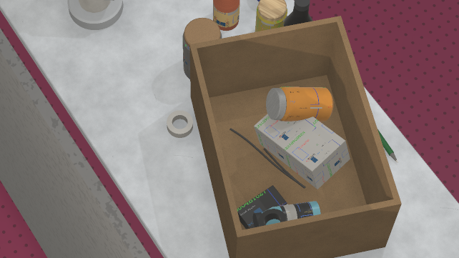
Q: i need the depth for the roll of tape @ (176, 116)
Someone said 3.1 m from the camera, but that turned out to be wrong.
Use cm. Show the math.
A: Real span ≈ 5.2 cm
Edge pixels: (166, 123), (192, 123)
Span in the image = 192 - 166 = 26 px
Focal length ≈ 1210 px
Distance from the camera = focal length * real span / span in the image = 1210 * 5.2 / 26 = 242.0 cm
